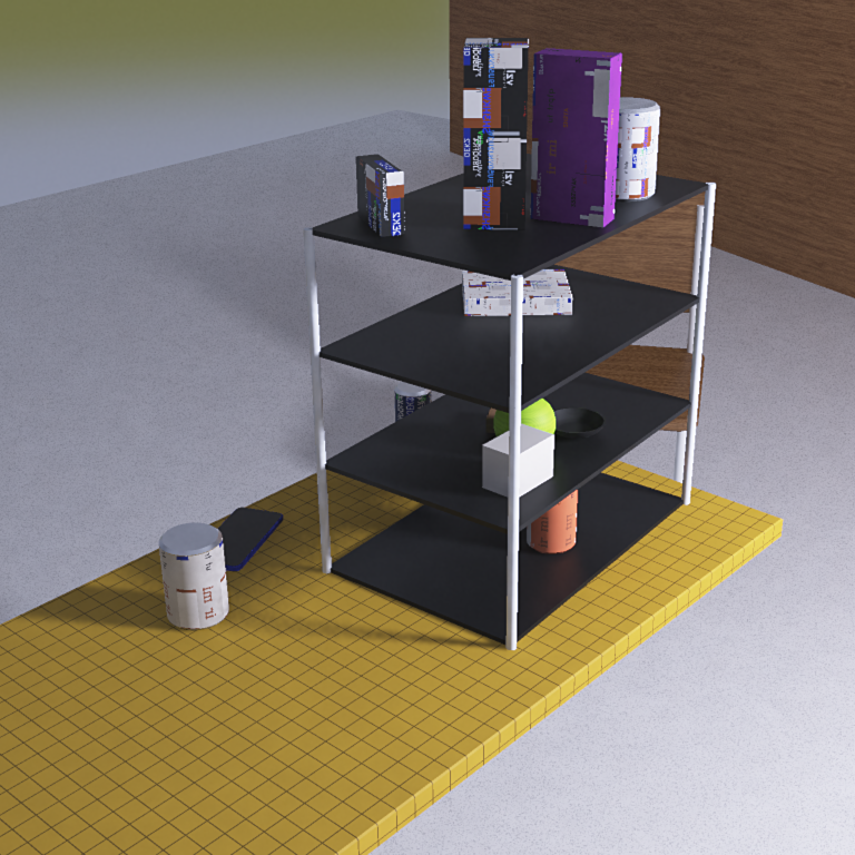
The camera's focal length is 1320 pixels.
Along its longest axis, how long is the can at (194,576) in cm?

Approximately 13 centimetres.

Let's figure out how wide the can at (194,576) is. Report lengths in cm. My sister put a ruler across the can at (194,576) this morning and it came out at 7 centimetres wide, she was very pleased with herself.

7 centimetres.

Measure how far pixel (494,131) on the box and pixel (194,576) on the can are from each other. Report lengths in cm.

Approximately 59 centimetres.

